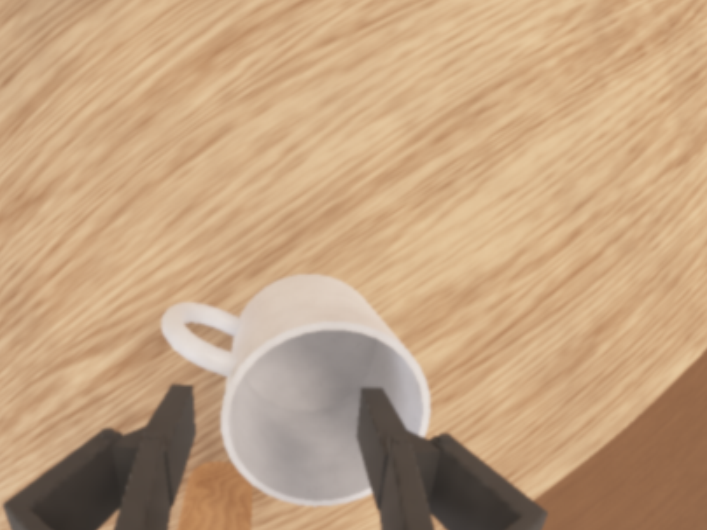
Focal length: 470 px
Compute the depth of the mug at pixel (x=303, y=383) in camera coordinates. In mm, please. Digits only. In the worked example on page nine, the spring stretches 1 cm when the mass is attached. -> 272
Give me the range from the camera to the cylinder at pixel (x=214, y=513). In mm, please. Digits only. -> 224
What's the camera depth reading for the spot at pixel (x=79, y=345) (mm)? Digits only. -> 246
